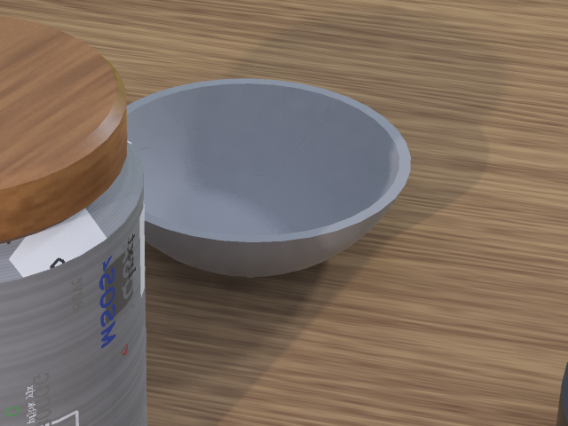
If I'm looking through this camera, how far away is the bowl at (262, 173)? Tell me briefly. It's about 52.3 centimeters away.
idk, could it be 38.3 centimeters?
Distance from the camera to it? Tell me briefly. Estimated at 52.3 centimeters.
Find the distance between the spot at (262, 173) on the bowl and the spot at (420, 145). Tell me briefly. I'd say 5.3 centimeters.
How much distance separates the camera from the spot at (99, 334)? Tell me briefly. Looks like 37.4 centimeters.
